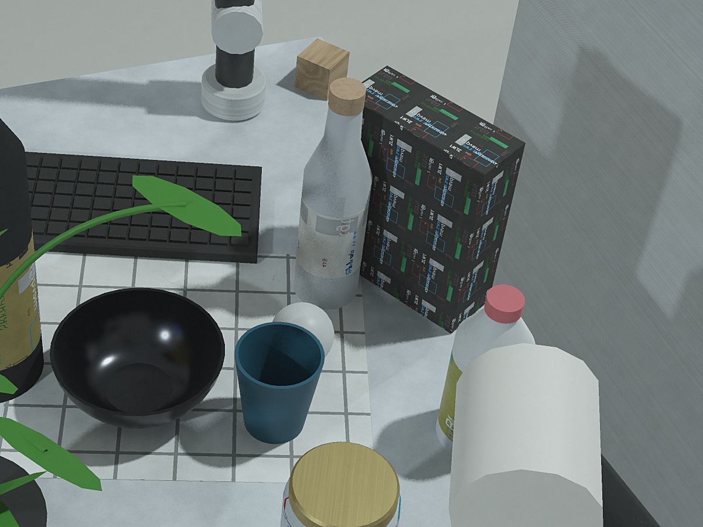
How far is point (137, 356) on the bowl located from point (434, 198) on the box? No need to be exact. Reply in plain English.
From point (137, 356) on the bowl to point (434, 198) on the box it is 29 cm.
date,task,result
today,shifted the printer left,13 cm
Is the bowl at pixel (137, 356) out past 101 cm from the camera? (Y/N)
Y
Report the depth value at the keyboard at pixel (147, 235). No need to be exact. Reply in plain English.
The distance from the camera to the keyboard at pixel (147, 235) is 131 cm.
